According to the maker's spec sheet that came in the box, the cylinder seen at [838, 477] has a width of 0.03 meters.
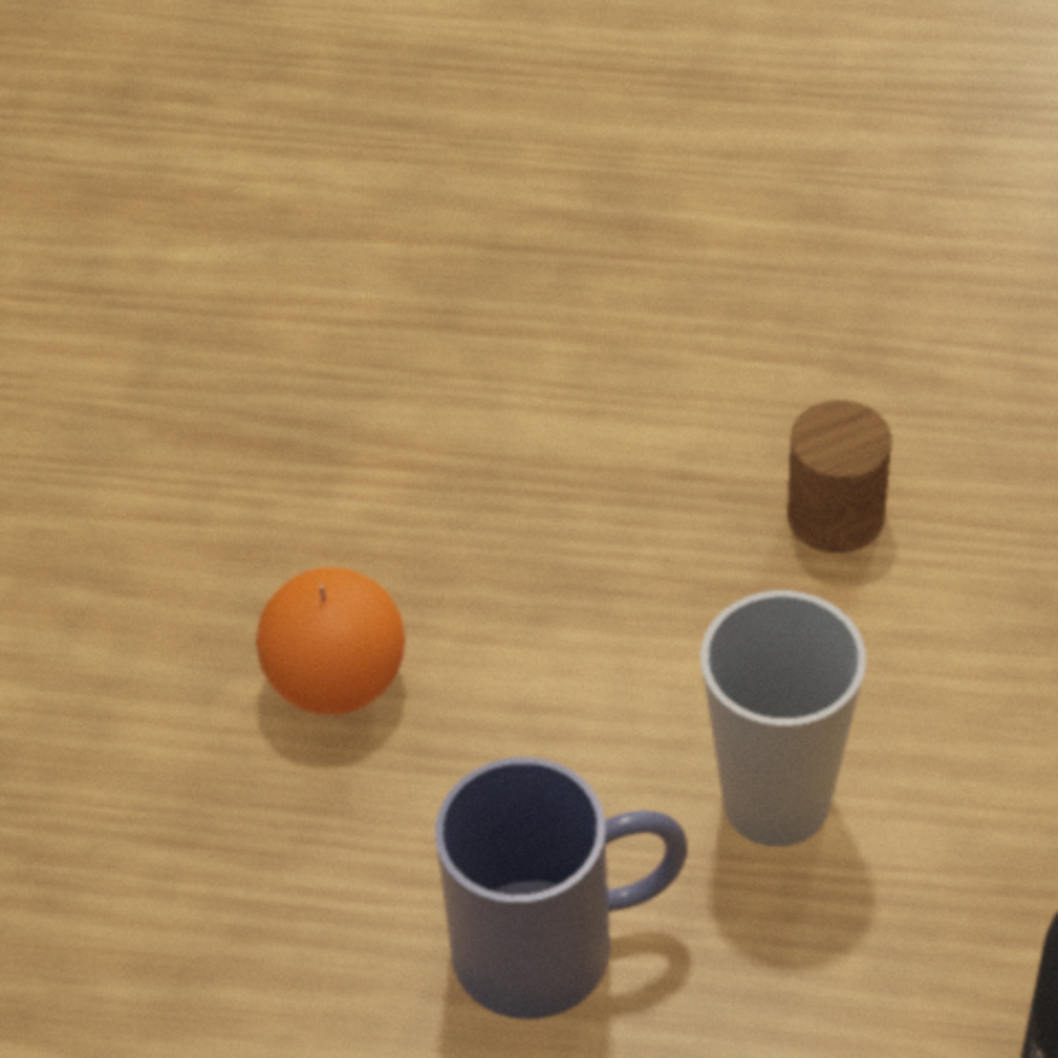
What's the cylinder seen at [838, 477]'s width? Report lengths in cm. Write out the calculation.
Physical span ≈ 3.0 cm (from the question)
Answer: 3.0 cm
